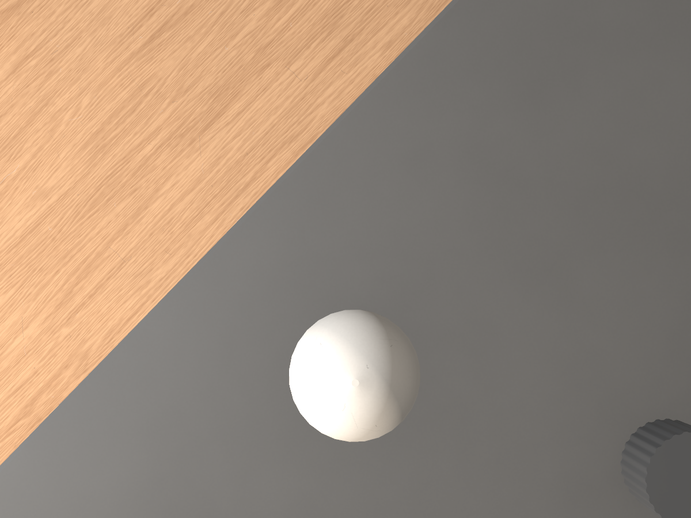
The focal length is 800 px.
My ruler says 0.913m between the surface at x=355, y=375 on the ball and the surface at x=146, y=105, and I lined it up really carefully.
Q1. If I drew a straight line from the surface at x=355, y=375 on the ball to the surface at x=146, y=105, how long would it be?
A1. 0.913m.

